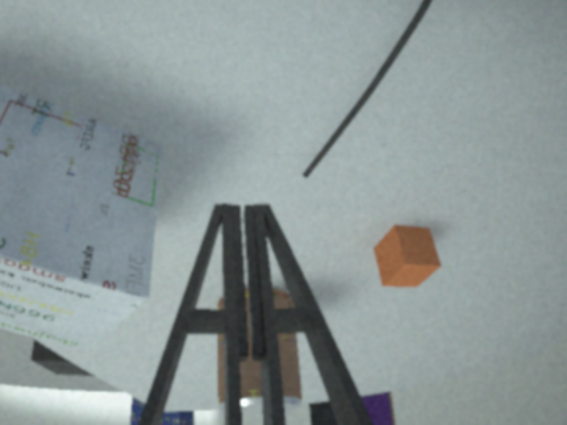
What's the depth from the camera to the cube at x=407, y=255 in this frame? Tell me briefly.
It's roughly 0.312 metres from the lens.
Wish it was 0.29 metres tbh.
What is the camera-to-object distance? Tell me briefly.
Somewhere near 0.312 metres.
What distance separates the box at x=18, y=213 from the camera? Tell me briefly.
That's 0.154 metres.
